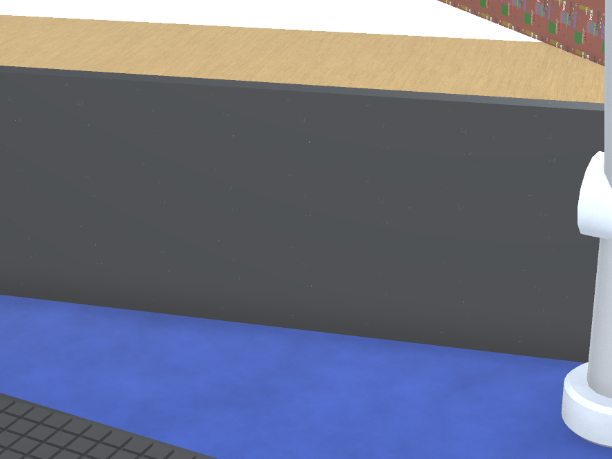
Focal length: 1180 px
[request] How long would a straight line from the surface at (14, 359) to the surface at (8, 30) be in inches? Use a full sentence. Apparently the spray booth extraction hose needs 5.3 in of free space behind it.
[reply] Going straight from the surface at (14, 359) to the surface at (8, 30) covers 175.5 in.
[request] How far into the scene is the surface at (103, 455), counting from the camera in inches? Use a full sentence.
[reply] Seen from the camera, the surface at (103, 455) lies at a depth of 34.2 in.
